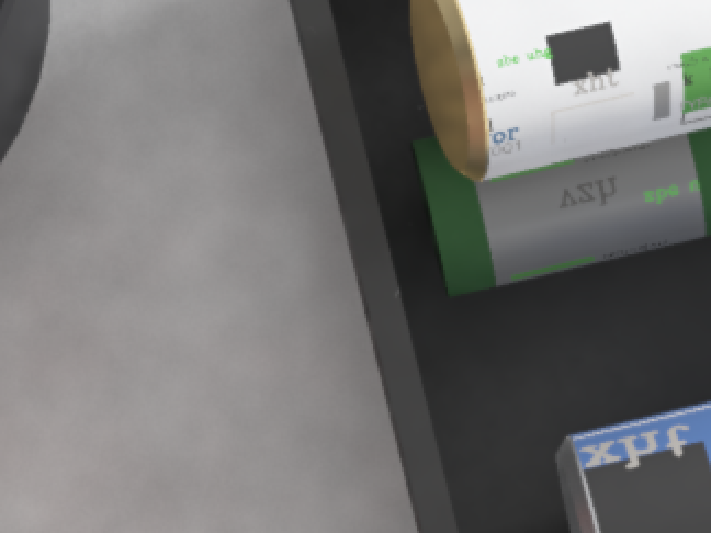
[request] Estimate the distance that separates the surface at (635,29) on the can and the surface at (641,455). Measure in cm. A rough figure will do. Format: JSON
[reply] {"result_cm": 13}
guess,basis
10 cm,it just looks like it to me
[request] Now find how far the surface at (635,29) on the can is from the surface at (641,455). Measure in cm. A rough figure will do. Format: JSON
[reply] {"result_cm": 13}
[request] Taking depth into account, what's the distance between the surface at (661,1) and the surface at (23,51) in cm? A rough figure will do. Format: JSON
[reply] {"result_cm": 20}
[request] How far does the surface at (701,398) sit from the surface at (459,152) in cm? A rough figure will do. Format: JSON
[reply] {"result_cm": 13}
